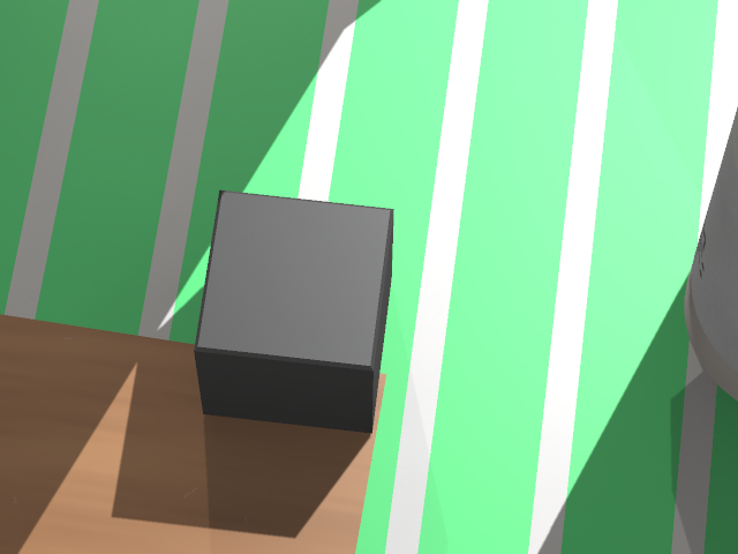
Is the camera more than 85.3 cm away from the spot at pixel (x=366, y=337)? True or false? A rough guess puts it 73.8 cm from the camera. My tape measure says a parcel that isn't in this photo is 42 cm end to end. false
